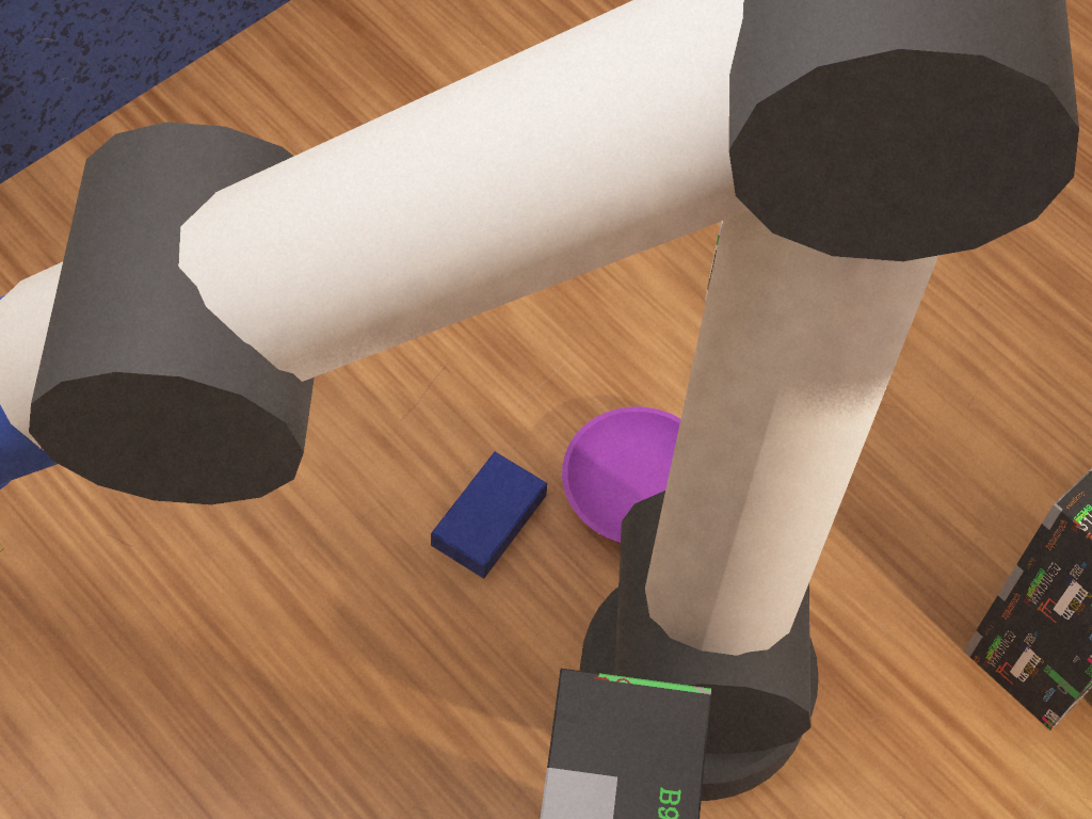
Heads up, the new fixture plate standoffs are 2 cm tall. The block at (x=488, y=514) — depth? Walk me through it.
True size: about 6.3 cm
Endpoints: (454, 560), (523, 468)
Apparent size = sqrt((523 - 454)^2 + (560 - 468)^2) = 115 px
Focal length: about 1860 px
Depth = focal length * true size / apparent size = 1860 * 6.3 / 115 = 101.9 cm
